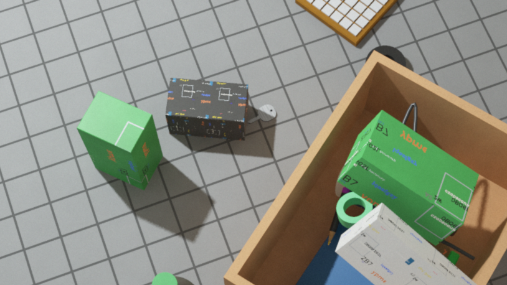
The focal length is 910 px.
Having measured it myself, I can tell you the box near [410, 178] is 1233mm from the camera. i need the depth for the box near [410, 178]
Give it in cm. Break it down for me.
Distance = 123.3 cm (as stated)
Answer: 123.3 cm
